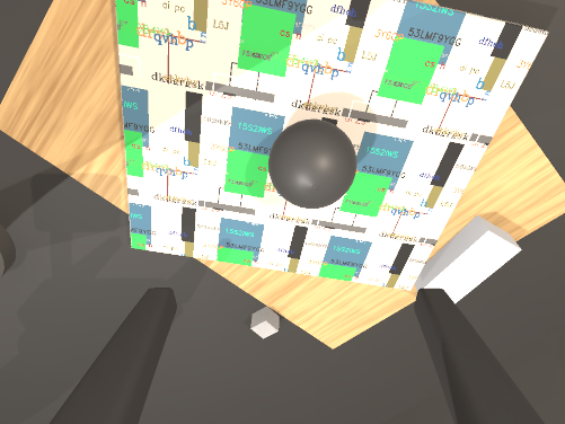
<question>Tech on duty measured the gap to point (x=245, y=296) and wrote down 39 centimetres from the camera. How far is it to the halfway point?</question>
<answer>19.5 centimetres</answer>
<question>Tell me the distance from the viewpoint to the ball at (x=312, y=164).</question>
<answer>21.3 centimetres</answer>
